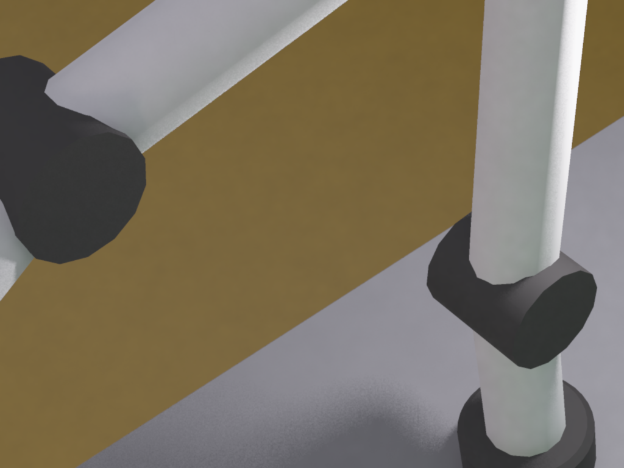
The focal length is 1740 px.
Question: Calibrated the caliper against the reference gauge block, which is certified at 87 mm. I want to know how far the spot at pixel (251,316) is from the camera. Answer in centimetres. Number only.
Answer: 210.9

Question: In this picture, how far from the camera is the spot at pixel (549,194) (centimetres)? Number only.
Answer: 81.1

